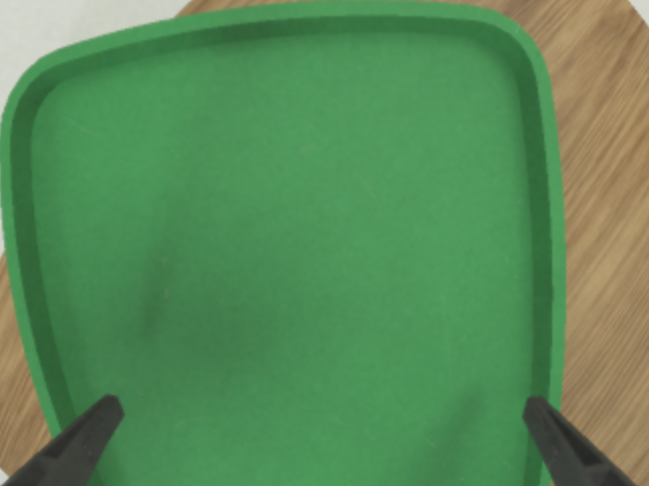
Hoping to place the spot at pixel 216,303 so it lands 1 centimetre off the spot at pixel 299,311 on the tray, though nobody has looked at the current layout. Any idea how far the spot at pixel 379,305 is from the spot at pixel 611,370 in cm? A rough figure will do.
10 centimetres
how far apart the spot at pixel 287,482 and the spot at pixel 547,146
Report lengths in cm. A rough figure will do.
12 centimetres
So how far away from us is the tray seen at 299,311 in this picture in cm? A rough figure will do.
11 centimetres
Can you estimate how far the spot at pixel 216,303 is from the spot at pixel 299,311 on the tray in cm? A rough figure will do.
2 centimetres
